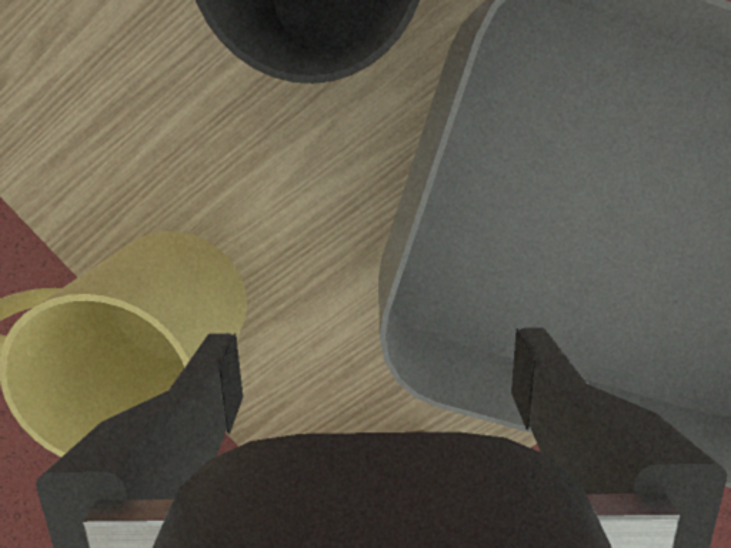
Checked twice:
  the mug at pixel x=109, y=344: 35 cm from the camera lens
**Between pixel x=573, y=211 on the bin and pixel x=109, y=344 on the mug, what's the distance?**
28.6 cm.

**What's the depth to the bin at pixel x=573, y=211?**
34.2 cm.

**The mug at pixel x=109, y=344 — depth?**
35 cm.

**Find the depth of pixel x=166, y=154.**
33.8 cm.

